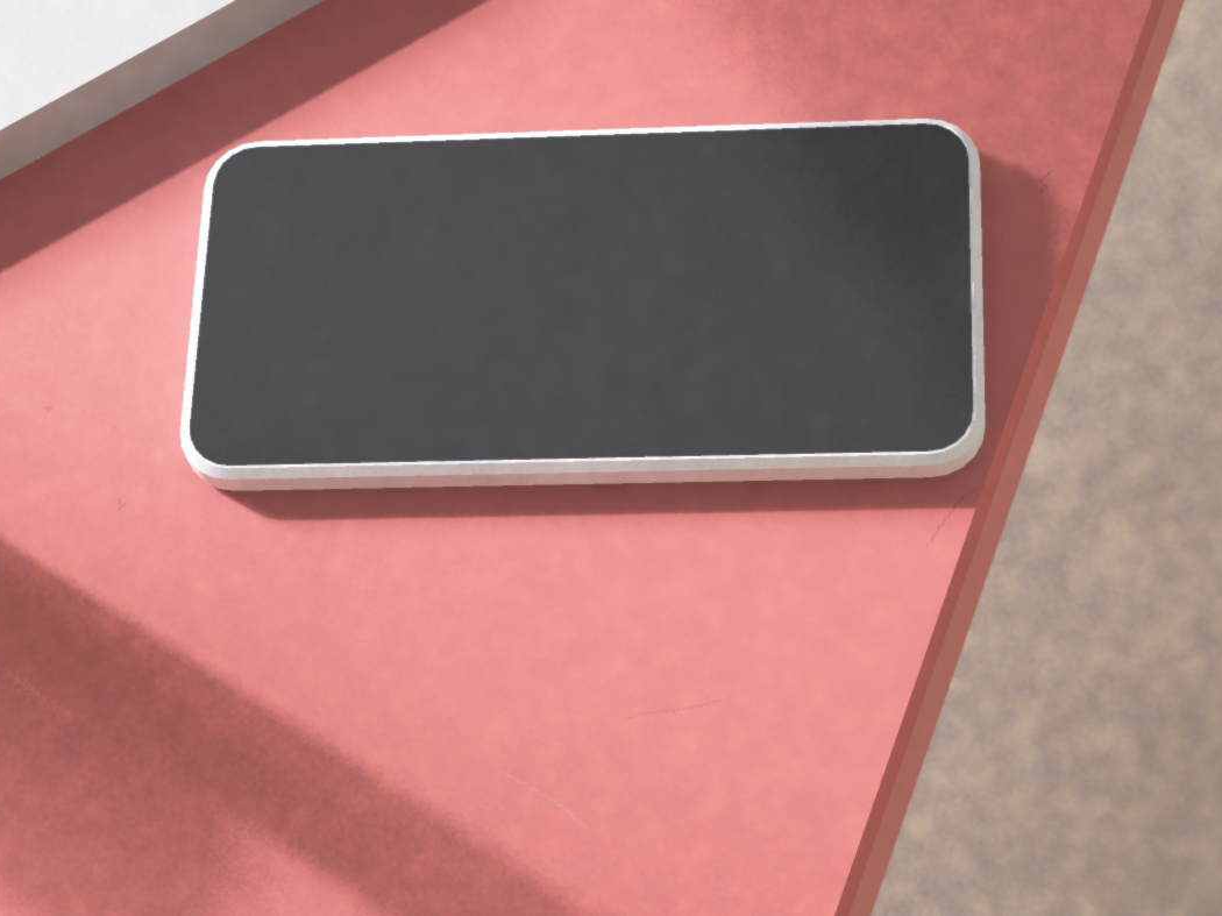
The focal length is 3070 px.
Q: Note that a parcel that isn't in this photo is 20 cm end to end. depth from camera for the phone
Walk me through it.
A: Real span ~ 14.2 cm
Opposite edges: (192, 312), (981, 297)
Apparent span = sqrt((981 - 192)**2 + (312 - 297)**2) = 789 px
Distance = focal length * real span / apparent span = 3070 * 14.2 / 789 = 55.3 cm
